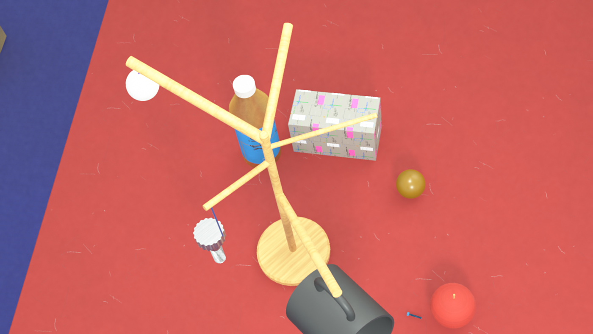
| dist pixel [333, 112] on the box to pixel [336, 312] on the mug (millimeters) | 377 |
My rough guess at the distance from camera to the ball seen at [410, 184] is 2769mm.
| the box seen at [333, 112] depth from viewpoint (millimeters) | 1320 |
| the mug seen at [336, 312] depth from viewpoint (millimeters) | 1035 |
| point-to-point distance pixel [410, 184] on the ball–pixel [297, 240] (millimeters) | 182 |
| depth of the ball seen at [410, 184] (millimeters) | 1290 |
